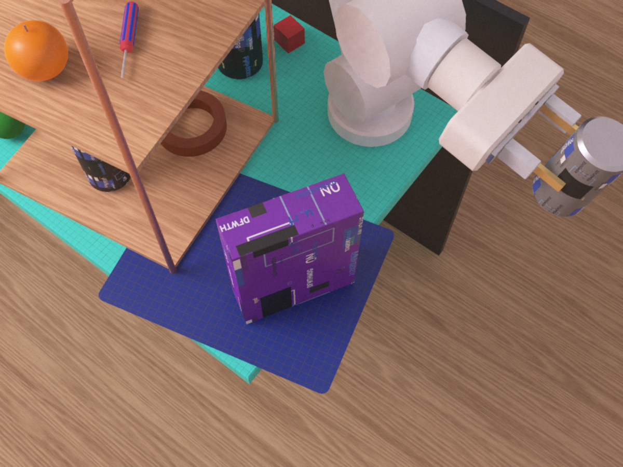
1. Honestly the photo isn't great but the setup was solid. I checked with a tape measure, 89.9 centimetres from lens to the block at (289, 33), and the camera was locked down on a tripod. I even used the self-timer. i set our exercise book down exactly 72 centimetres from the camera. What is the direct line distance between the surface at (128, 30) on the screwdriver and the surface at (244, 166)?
22.8 centimetres
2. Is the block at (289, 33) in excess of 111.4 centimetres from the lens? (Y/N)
N
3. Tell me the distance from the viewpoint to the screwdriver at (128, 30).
65.8 centimetres
